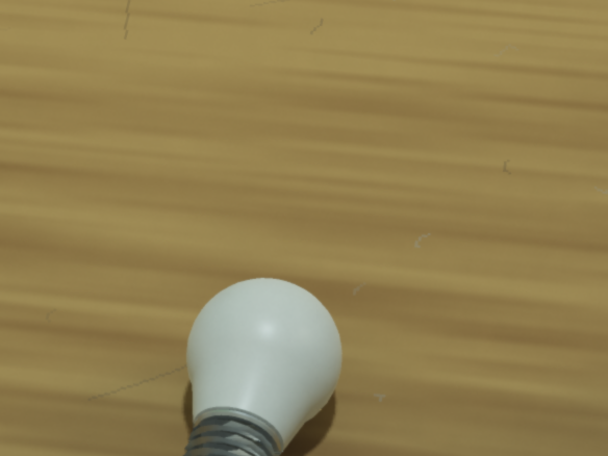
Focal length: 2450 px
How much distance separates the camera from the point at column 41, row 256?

40.3 centimetres.

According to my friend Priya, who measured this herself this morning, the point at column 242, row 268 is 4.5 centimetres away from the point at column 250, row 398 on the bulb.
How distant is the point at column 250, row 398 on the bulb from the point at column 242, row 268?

4.5 centimetres.

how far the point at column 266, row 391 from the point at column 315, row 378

0.9 centimetres.

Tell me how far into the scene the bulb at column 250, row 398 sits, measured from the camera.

36.4 centimetres.

